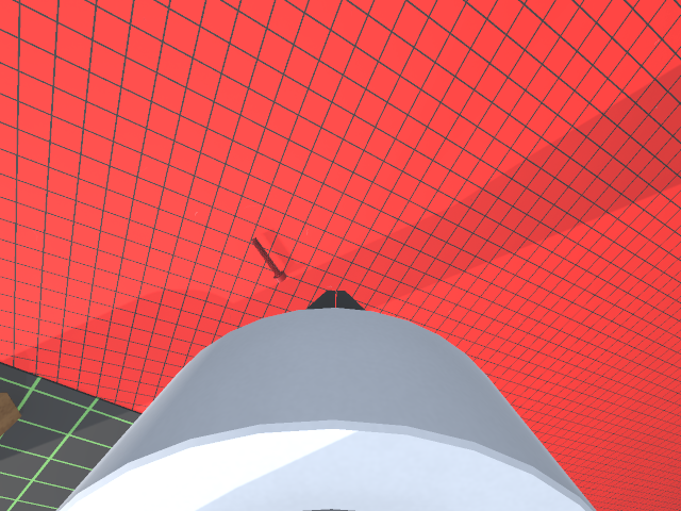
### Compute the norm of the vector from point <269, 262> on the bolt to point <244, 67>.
They're about 9.9 centimeters apart.

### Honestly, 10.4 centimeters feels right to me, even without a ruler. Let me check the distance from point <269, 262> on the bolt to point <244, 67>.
It's about 9.9 centimeters.

